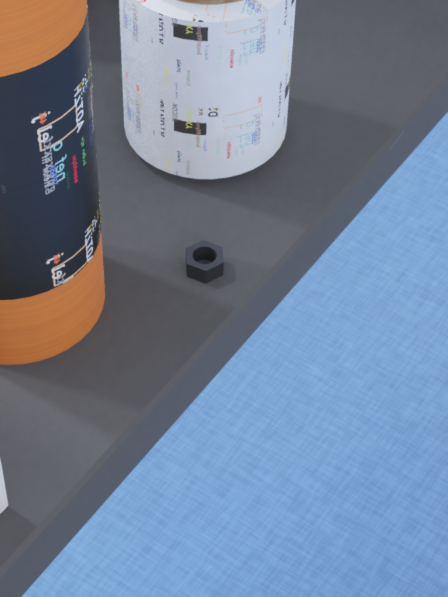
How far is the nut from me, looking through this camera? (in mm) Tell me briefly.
Somewhere near 612 millimetres.
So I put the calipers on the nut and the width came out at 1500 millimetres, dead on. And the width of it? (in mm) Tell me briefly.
It looks closer to 16 millimetres, so I'd double-check that 1500 millimetres.
